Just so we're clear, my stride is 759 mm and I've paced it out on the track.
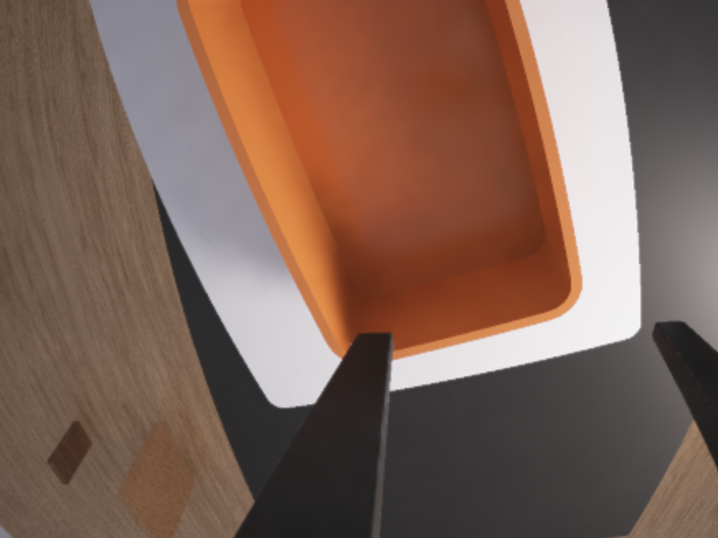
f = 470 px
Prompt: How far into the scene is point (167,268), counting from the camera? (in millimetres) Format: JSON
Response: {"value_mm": 1578}

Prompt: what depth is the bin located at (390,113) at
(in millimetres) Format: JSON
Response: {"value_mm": 324}

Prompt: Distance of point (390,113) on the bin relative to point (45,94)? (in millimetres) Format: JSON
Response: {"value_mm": 1591}

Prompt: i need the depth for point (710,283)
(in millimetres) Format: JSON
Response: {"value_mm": 350}

